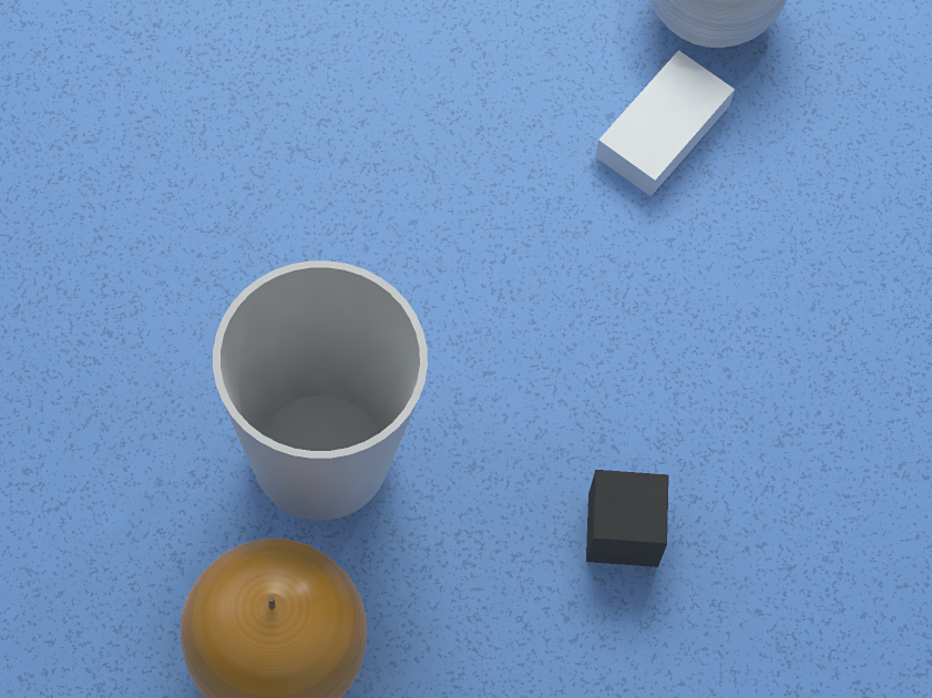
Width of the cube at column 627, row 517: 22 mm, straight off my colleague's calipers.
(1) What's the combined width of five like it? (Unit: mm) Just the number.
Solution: 110
